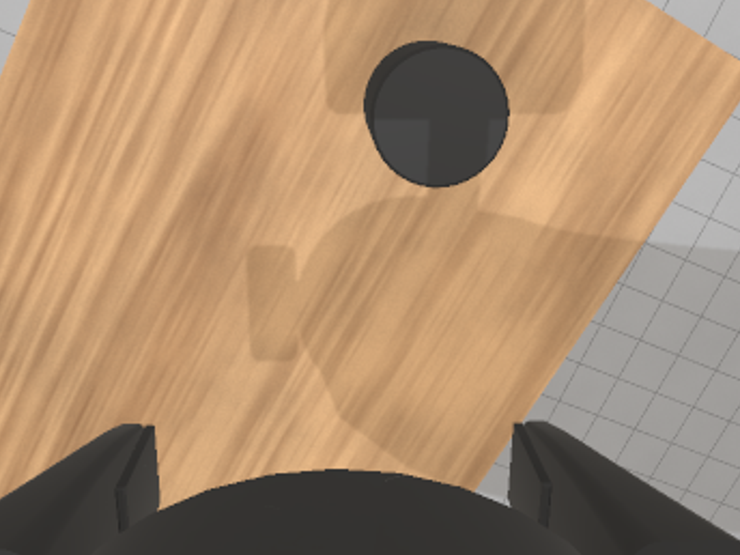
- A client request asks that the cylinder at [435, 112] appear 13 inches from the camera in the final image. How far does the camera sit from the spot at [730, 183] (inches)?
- 11.8 inches
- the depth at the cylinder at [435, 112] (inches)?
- 9.7 inches
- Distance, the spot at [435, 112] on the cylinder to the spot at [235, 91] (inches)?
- 2.9 inches
